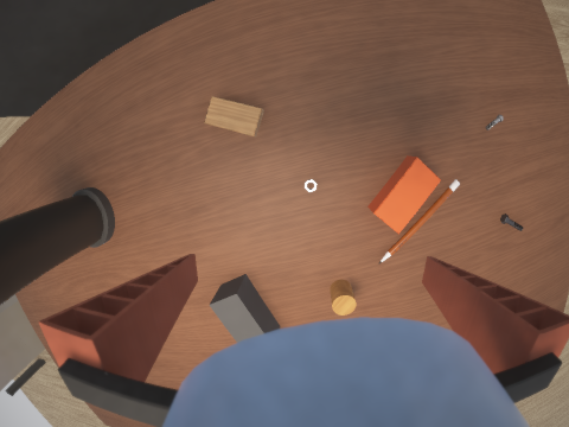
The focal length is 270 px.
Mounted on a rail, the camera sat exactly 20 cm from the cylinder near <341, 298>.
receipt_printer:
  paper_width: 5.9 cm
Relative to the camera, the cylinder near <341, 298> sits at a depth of 20 cm.
